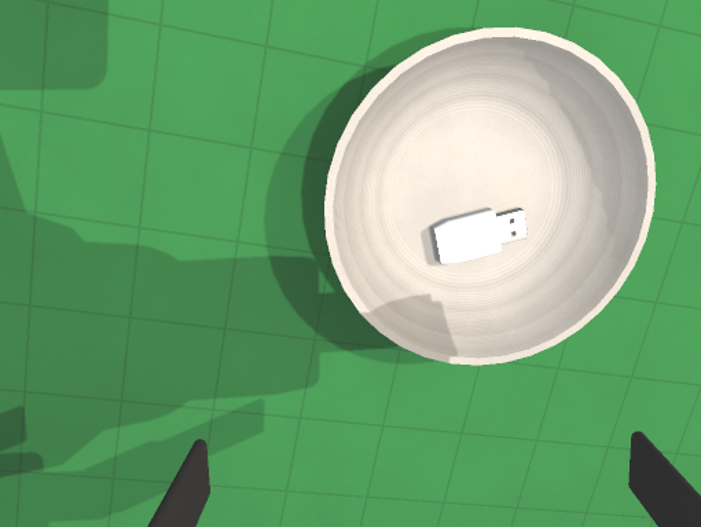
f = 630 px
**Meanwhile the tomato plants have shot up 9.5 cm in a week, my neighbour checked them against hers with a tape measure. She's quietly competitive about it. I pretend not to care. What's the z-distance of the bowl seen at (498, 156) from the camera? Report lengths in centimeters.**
approximately 24.7 cm

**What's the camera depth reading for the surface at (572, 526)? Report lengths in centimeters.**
approximately 31.3 cm

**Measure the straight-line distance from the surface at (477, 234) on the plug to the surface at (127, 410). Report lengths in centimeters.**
approximately 16 cm

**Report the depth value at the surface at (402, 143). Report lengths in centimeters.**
approximately 24 cm

